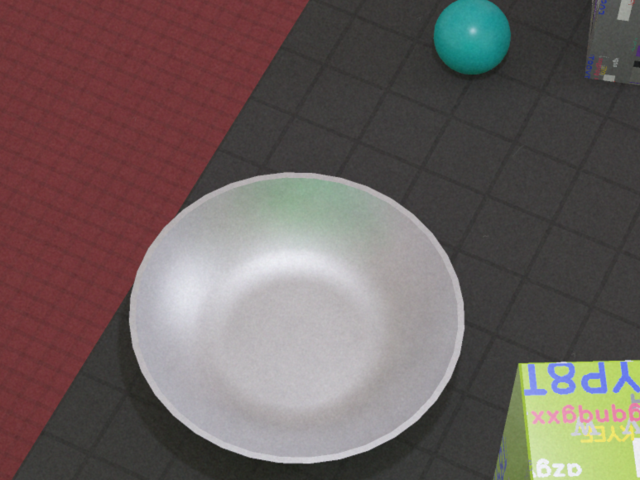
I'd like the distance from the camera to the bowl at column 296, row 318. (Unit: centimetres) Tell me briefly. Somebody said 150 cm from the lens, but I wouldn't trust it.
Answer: About 109 cm.
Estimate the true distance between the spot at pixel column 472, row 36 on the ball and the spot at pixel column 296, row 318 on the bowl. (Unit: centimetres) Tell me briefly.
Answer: ~18 cm
